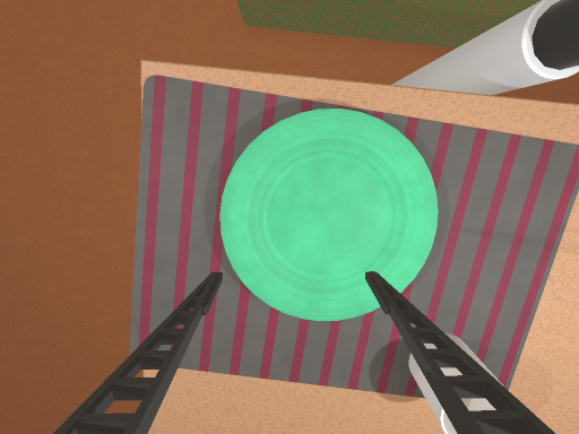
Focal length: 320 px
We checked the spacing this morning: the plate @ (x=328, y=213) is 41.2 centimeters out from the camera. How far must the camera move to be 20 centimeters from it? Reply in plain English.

That comes to 21.2 centimeters.

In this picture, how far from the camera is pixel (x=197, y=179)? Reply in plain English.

That's 40.4 centimeters.

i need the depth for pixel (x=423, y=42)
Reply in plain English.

121 centimeters from the camera.

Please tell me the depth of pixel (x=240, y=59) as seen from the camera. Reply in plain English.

It's 123.7 centimeters away.

